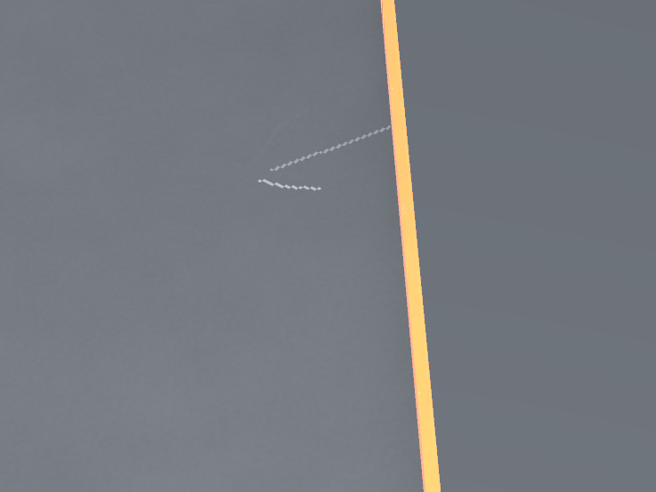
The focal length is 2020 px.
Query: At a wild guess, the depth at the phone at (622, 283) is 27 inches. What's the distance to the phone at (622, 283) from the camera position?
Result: 12.3 inches
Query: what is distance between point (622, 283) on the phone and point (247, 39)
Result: 3.6 inches
